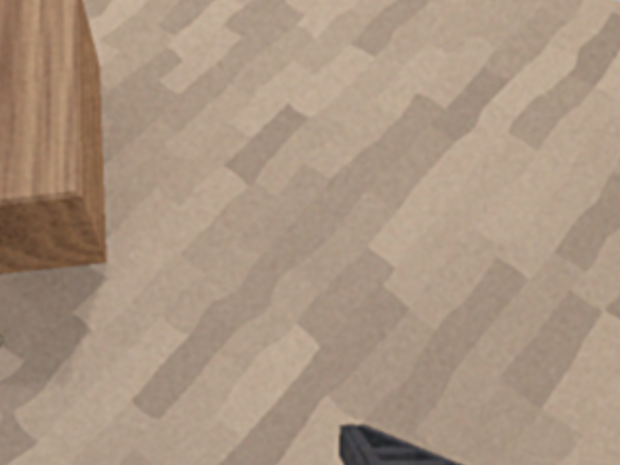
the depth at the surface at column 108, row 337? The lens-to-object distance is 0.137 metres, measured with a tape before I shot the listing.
0.137 metres.
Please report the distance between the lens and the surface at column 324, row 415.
0.134 metres.
